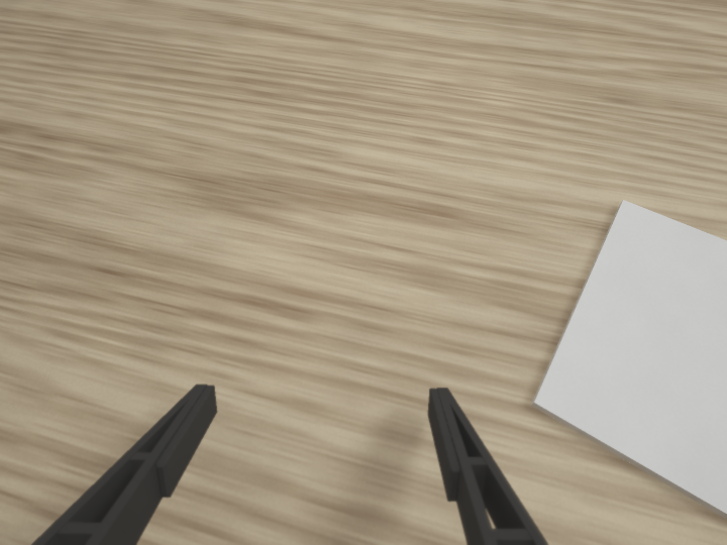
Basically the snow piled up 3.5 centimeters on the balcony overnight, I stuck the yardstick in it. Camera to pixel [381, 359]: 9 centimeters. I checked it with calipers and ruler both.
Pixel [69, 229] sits 11.1 centimeters from the camera.
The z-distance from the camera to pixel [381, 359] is 9 centimeters.
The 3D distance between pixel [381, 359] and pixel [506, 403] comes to 2.7 centimeters.
